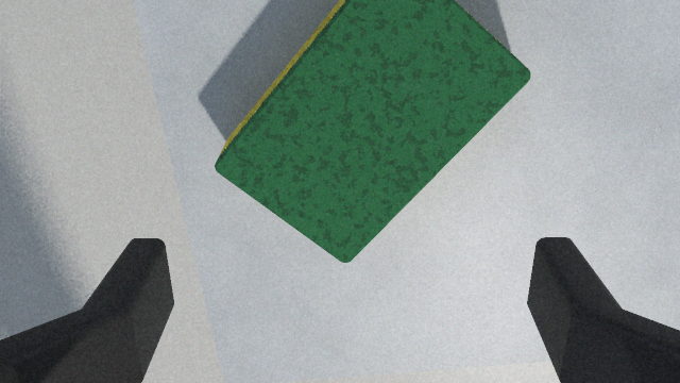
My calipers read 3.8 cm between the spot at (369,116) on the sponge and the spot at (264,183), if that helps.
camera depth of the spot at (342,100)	17.9 cm
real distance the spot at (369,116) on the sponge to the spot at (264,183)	3.8 cm
